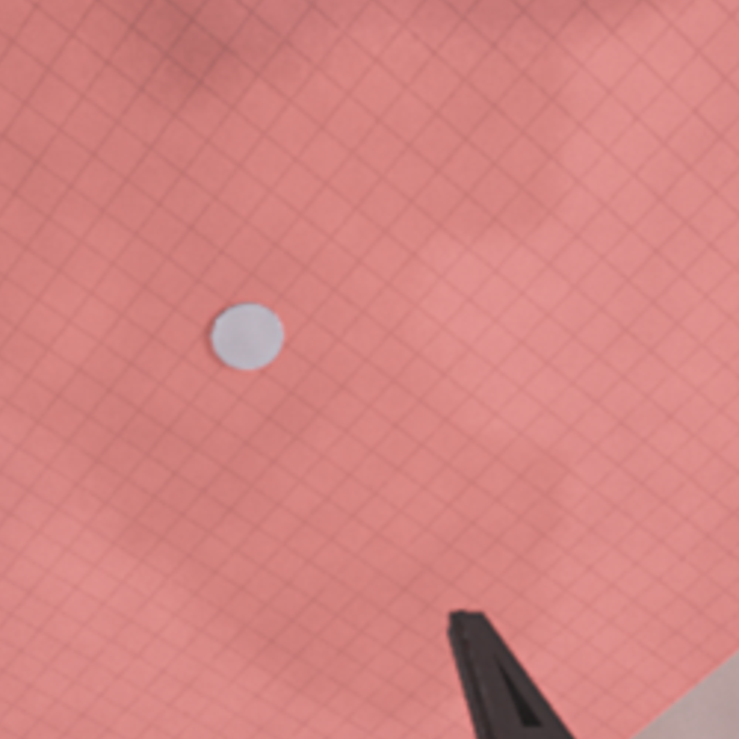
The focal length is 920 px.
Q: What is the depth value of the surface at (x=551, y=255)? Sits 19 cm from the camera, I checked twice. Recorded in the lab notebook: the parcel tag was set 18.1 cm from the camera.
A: 19 cm
